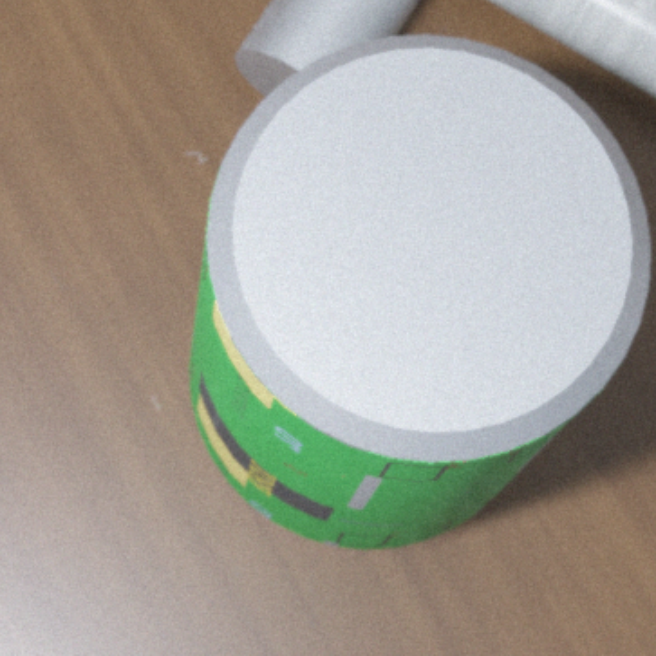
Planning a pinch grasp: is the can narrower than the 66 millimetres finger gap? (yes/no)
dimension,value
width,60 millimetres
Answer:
yes
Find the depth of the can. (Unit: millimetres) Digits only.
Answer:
294
